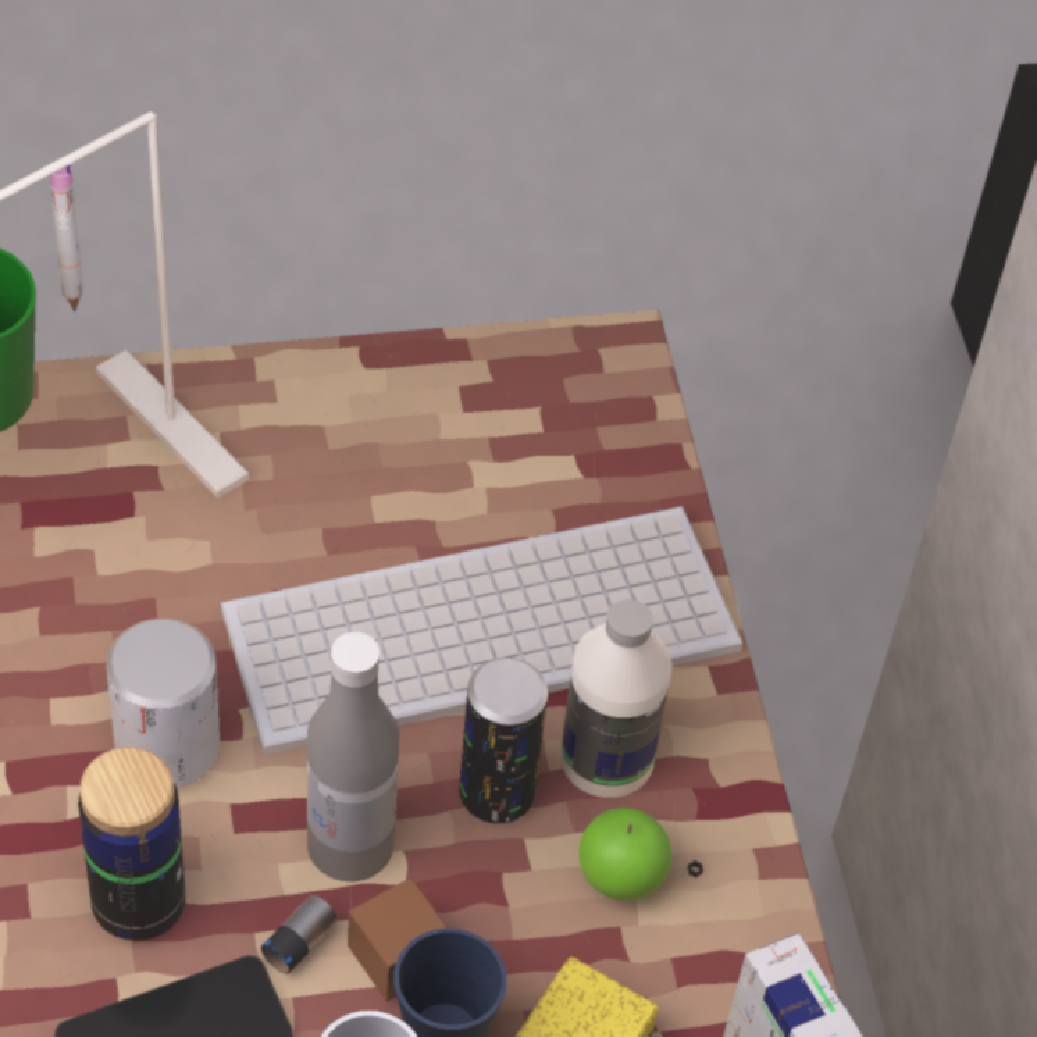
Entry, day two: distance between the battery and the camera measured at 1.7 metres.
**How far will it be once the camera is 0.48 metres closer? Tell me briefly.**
That would be 1.22 metres.

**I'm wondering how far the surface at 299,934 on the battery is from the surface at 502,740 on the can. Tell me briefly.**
It comes to 0.18 metres.

